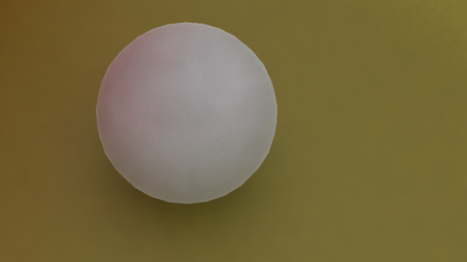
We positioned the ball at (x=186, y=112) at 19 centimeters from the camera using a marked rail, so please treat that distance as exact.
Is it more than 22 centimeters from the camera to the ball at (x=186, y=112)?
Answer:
Nope.
